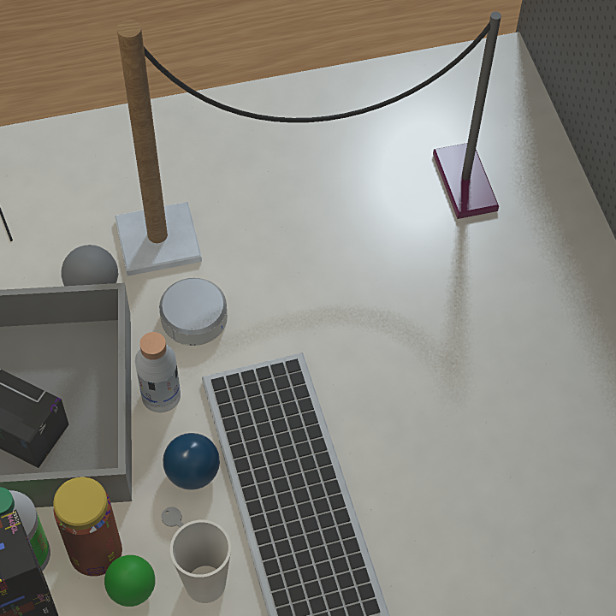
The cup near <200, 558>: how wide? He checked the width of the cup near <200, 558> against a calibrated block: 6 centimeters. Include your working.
Real span = 6.0 cm (as stated)
There's nothing to calculate: the width is 6.0 cm.
